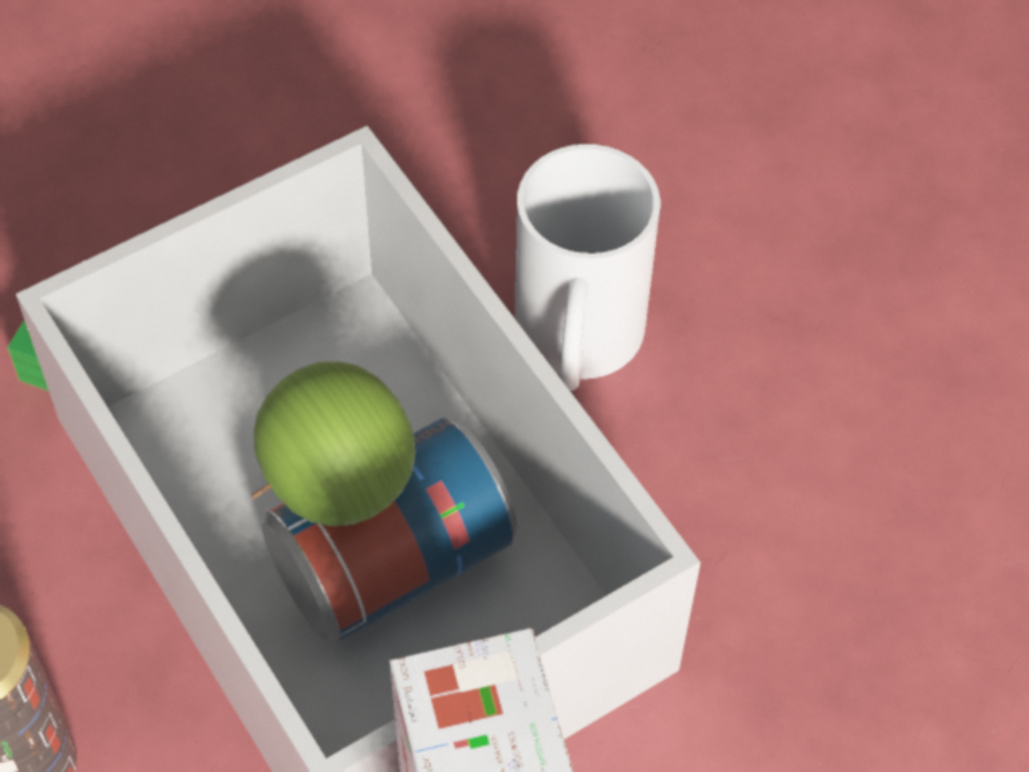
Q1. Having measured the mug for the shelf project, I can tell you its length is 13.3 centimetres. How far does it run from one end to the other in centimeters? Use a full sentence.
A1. The span of the mug along its longest direction is 13.3 centimetres.

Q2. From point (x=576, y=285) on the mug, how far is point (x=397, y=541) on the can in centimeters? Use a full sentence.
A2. In the real scene, point (x=576, y=285) on the mug and point (x=397, y=541) on the can are separated by 16.3 centimetres, point to point.

